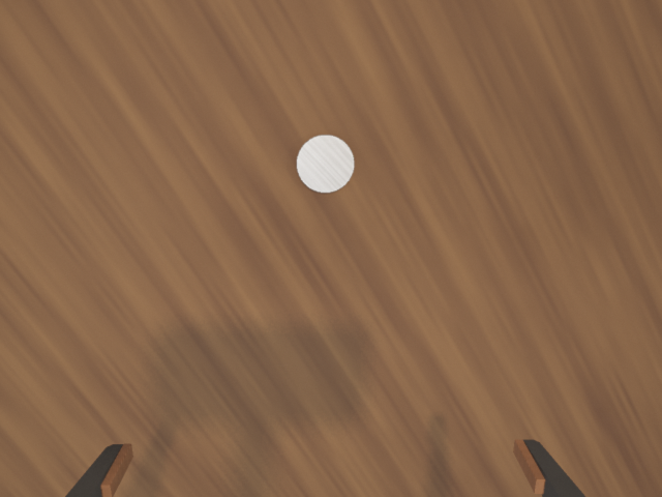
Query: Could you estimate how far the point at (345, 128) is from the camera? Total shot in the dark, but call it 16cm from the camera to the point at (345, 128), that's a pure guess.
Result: 20.8cm
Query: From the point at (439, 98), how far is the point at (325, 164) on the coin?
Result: 5.1cm
